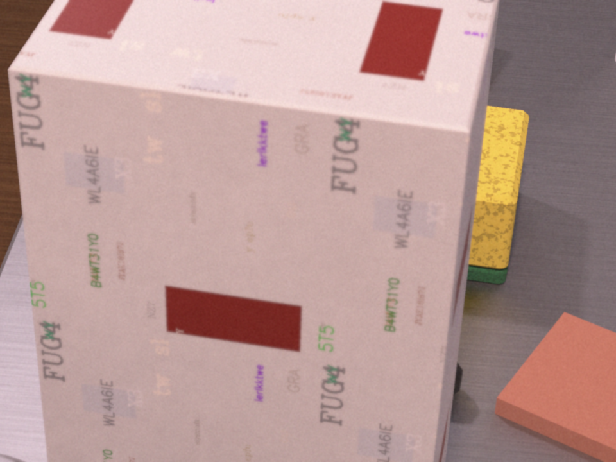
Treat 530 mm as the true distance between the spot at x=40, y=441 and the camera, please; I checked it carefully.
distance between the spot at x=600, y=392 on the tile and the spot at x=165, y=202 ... 221 mm
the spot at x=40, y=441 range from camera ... 530 mm
